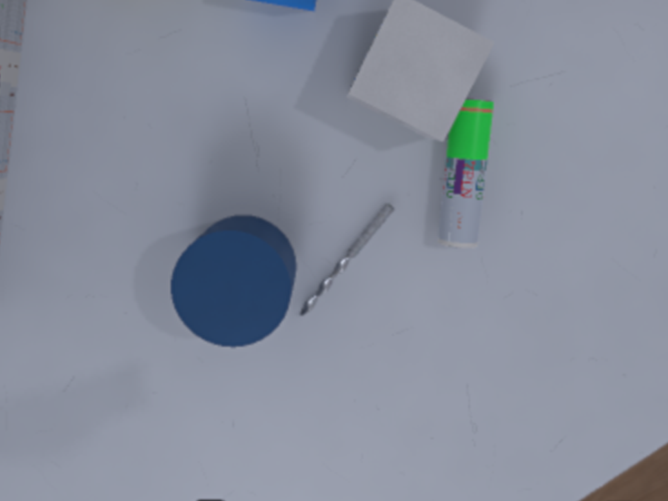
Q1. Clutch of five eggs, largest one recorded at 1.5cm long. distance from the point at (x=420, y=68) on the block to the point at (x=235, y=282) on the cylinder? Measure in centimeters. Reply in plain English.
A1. It comes to 11cm.

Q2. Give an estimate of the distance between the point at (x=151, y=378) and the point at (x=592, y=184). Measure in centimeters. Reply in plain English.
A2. About 23cm apart.

